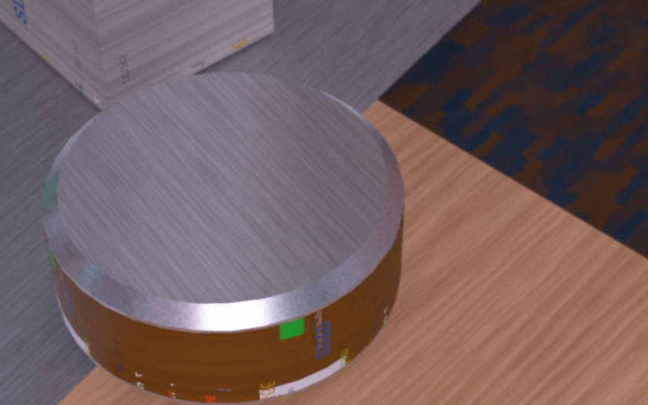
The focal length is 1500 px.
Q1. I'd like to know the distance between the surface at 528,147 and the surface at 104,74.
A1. Approximately 127.2 centimeters.

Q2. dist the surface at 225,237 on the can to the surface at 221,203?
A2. Approximately 1.1 centimeters.

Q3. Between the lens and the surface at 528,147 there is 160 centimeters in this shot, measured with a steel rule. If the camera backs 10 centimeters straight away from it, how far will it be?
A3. 170 centimeters.

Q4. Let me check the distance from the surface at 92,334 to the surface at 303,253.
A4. Approximately 5.1 centimeters.

